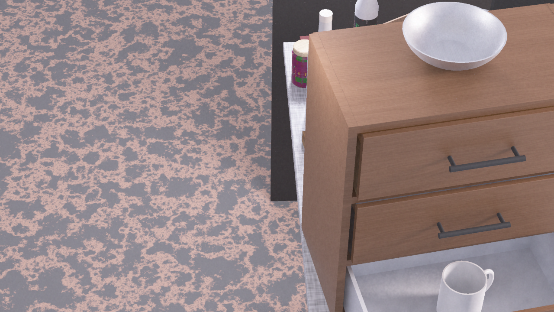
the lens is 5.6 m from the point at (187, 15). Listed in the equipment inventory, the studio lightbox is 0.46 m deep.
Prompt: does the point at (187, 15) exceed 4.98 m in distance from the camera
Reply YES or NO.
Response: YES

